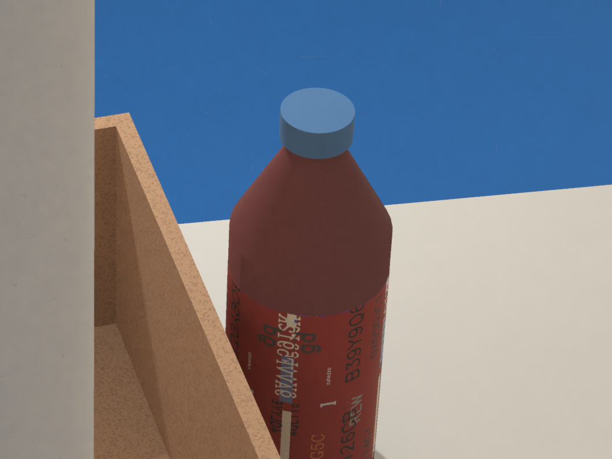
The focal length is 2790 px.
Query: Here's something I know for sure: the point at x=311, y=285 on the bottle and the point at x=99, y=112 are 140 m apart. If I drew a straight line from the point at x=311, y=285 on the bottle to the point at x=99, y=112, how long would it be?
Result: 140 m can't be right. It looks like about 136 centimetres.
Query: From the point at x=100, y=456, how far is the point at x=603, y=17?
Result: 145.9 centimetres
